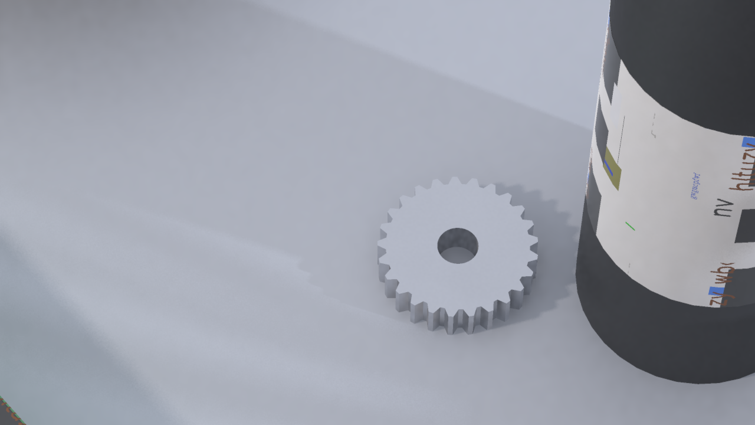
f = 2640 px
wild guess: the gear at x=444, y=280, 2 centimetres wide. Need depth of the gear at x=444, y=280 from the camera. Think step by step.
Physical size ≈ 4.0 cm
Endpoints: (377, 256), (537, 256)
Size in the image = 537 - 377 = 160 px
Distance from the camera = focal length · physical size / size in the image = 2640 · 4.0 / 160 = 66.0 cm
